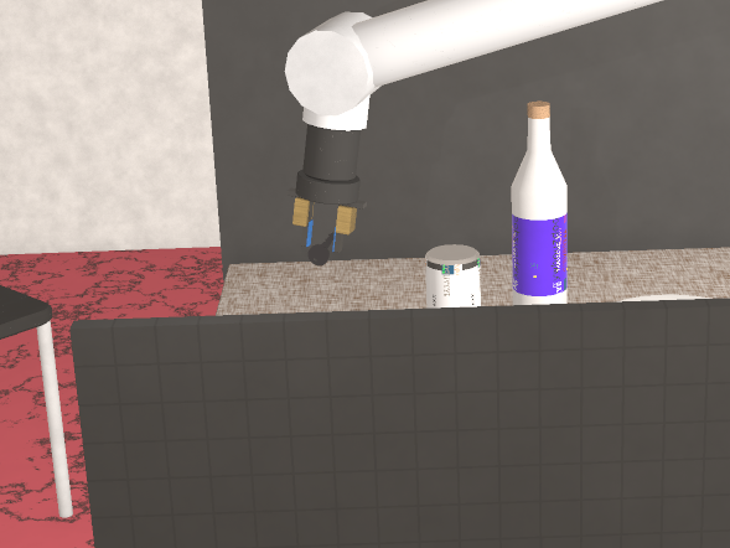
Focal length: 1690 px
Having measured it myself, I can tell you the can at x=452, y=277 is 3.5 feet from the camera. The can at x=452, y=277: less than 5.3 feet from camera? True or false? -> true
